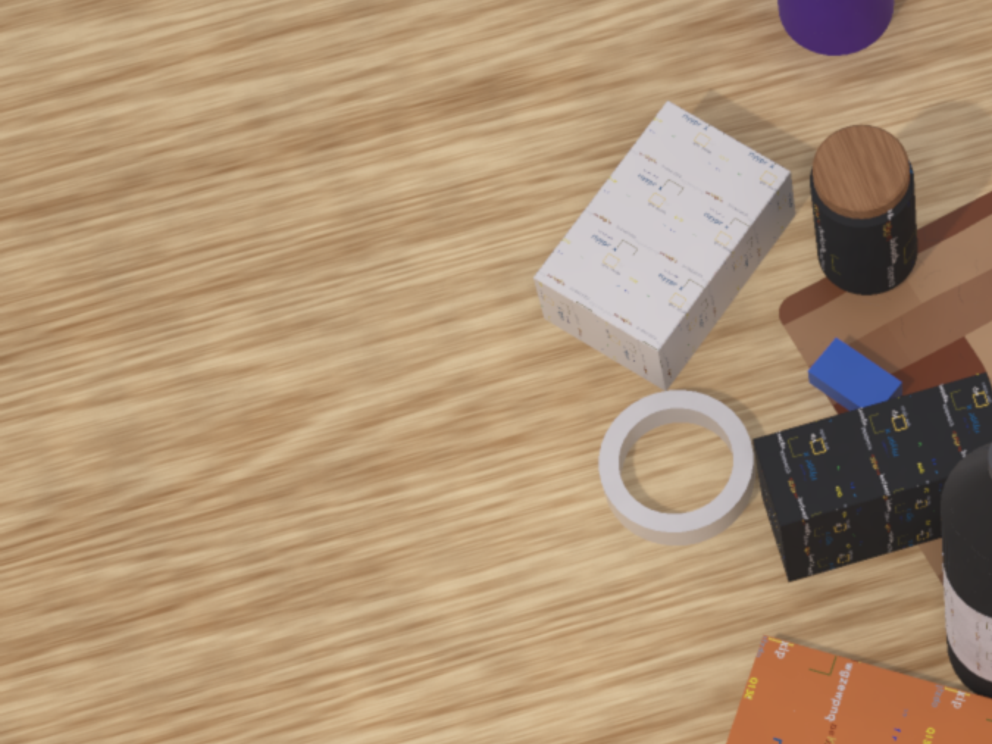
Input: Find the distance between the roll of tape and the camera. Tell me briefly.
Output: The depth at the roll of tape is 256 cm.
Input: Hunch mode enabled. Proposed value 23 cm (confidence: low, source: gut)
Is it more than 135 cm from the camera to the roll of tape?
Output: yes
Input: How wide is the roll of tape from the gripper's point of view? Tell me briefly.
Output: Width-wise, the roll of tape comes in at 10 cm.
